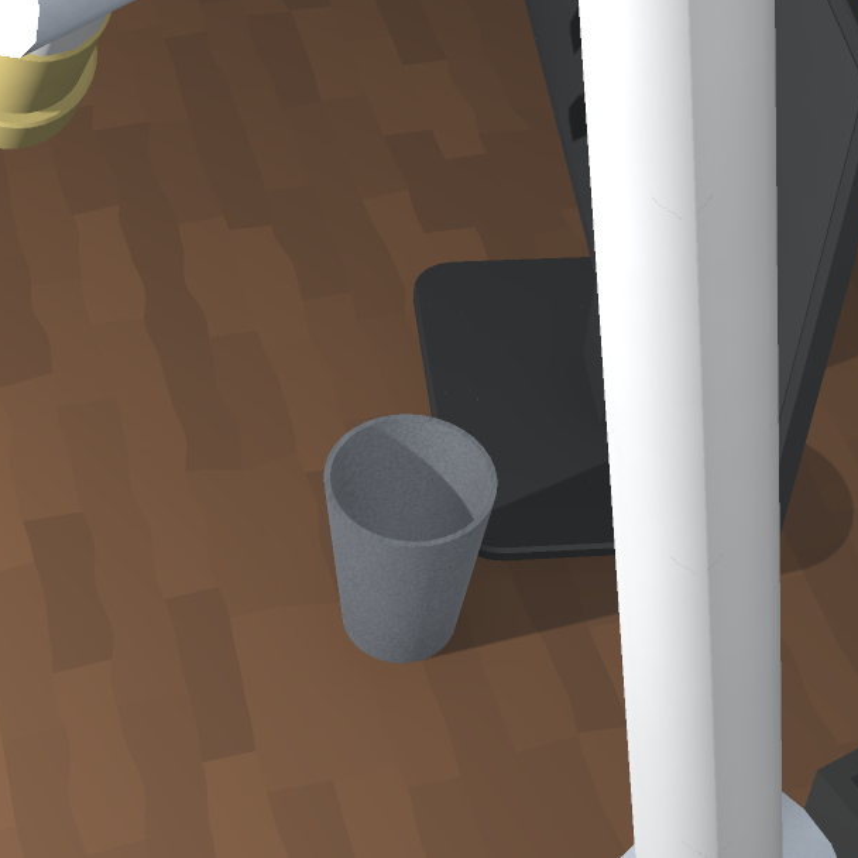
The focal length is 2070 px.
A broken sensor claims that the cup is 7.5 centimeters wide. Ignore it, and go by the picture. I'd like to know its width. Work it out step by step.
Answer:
Depth ≈ 96.3 cm
Opposite edges: (333, 548), (485, 527)
Apparent size = √((485 − 333)² + (548 − 527)²) = 153 px
Real size = depth × apparent size ÷ focal length = 96.3 × 153 ÷ 2070 = 7.1 cm
